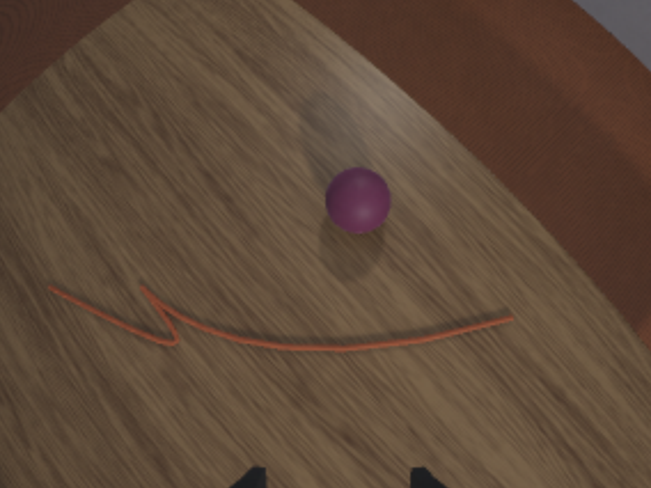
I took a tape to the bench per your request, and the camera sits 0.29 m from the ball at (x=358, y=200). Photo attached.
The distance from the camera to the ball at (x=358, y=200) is 0.29 m.
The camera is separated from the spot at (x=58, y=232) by 0.34 m.
